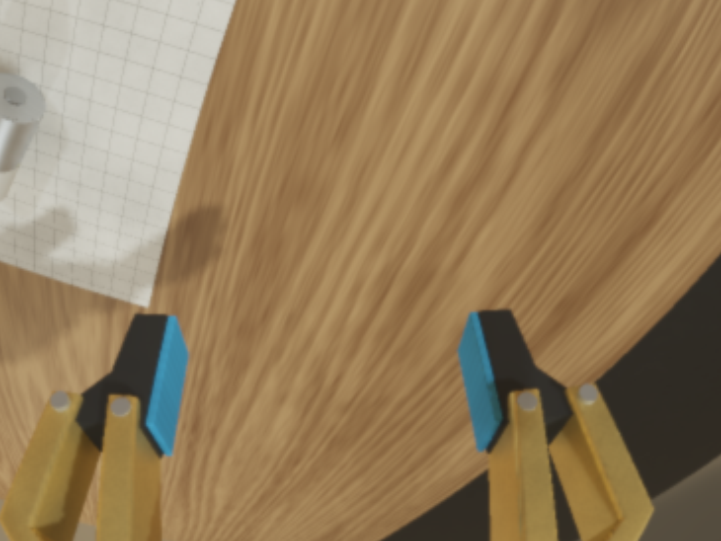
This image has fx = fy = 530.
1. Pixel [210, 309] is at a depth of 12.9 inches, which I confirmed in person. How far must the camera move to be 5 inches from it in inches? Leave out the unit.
7.9
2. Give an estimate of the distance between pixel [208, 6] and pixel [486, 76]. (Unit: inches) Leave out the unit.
5
